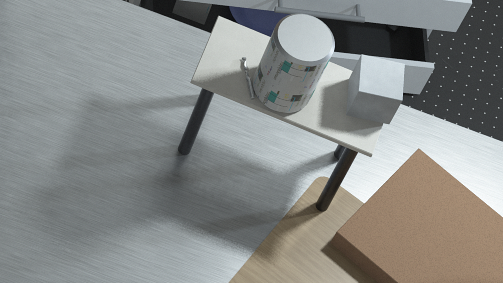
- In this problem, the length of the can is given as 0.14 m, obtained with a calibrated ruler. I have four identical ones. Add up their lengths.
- 0.56 m
